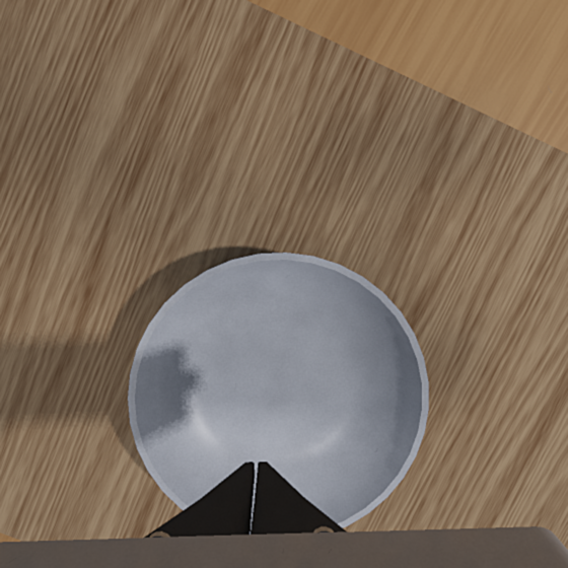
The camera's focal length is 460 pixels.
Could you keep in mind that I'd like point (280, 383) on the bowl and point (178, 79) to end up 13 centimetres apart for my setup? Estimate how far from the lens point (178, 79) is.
21.5 centimetres
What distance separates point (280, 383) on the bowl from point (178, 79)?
15.3 centimetres
